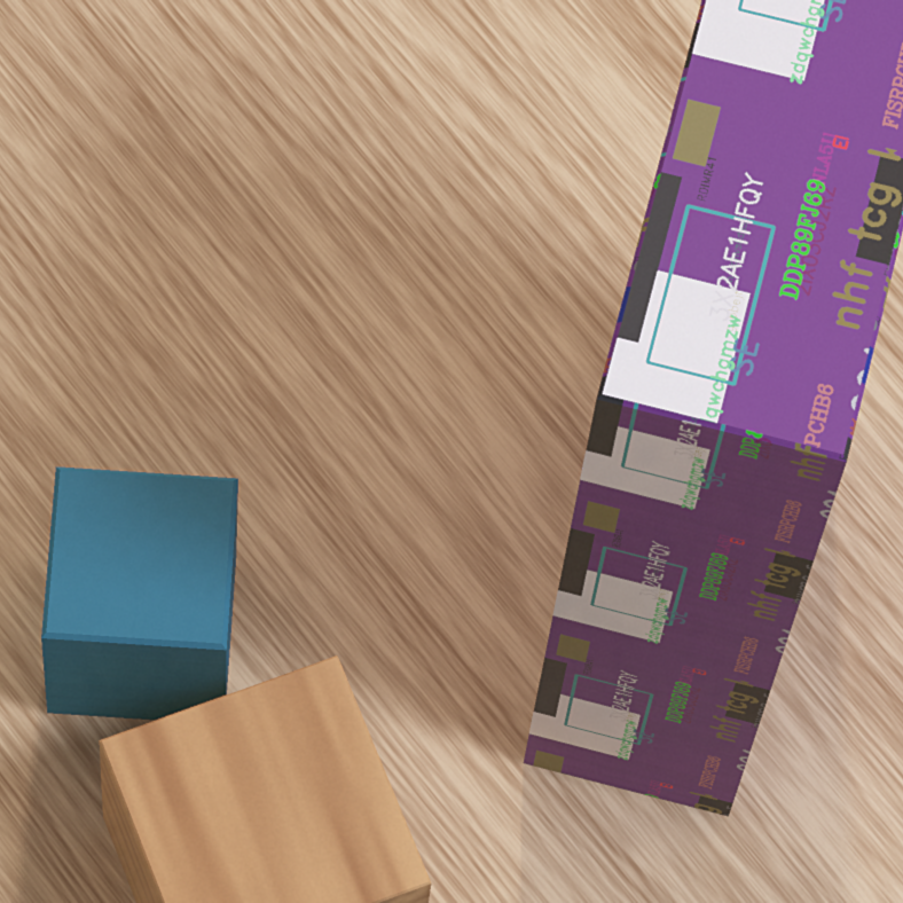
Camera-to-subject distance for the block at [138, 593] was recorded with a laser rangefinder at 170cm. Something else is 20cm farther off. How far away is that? 190cm
